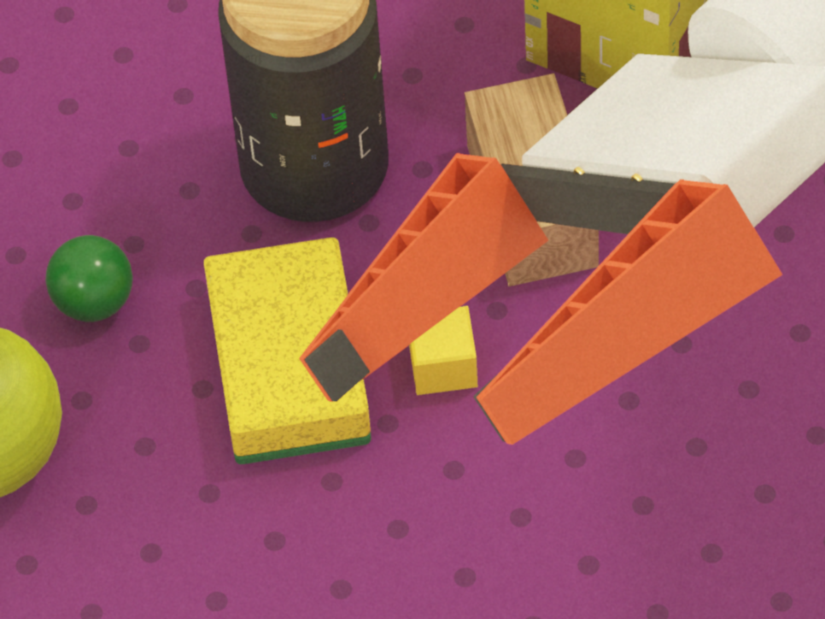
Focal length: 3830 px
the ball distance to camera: 1.59 meters
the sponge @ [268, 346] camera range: 1.58 meters
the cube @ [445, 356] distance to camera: 1.58 meters
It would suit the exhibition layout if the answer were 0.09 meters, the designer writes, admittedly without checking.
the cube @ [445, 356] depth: 1.58 meters
